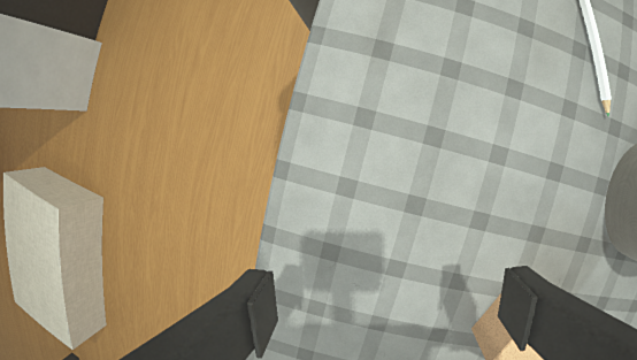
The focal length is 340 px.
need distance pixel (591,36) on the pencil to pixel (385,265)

22.2 cm.

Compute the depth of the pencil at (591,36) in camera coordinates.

16.7 cm.

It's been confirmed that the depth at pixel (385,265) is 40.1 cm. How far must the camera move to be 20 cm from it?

20.1 cm.

